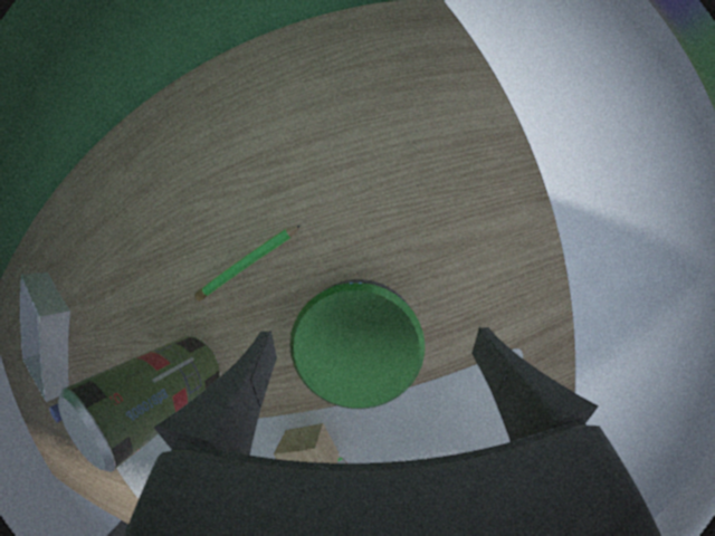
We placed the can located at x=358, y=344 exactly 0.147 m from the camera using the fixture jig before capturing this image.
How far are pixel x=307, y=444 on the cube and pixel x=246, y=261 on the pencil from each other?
0.135 m

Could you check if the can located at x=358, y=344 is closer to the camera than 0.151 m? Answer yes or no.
Yes

